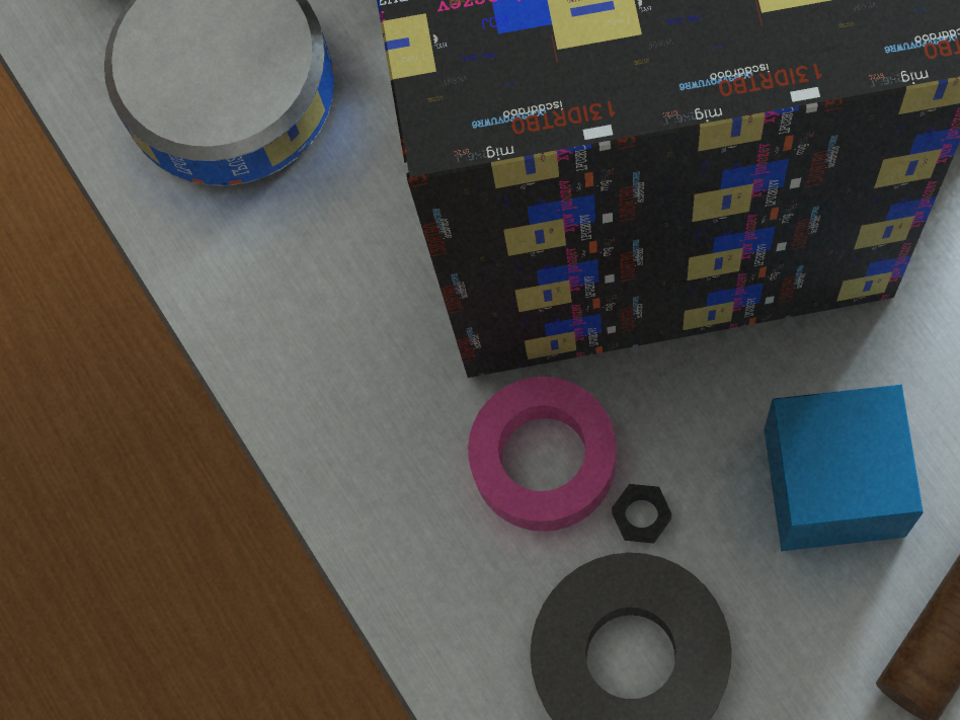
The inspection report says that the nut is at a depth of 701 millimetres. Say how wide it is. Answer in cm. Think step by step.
Distance from the camera ≈ 70.1 cm, as given
Endpoints: (611, 510), (671, 516)
Apparent size = √((671 − 611)² + (516 − 510)²) = 60 px
Focal length ≈ 1920 px
Actual size = distance from the camera × apparent size / focal length = 70.1 × 60 / 1920 = 2.2 cm
